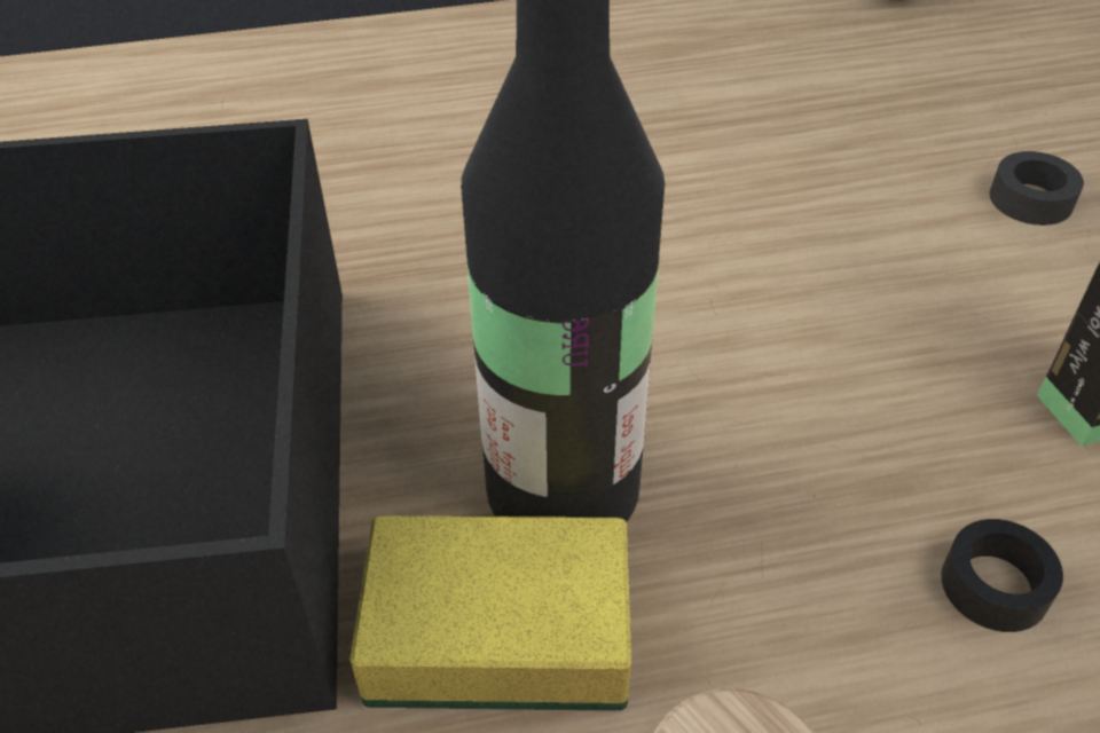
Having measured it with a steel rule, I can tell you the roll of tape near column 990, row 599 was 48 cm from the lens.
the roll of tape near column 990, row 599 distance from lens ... 48 cm
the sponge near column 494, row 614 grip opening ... 11 cm
